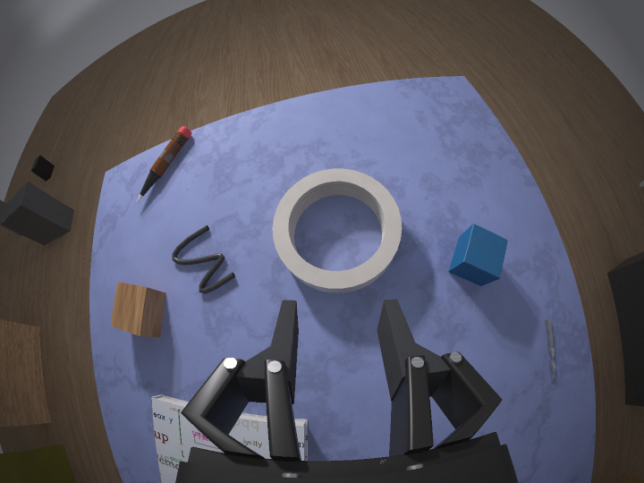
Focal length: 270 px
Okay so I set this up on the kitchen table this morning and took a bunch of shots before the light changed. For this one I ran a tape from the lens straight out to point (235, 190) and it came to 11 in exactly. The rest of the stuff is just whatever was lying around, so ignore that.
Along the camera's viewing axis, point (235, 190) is 11 in out.
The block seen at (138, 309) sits 8.3 in from the camera.
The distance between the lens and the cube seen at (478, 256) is 7.6 in.
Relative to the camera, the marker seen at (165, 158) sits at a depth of 11.5 in.
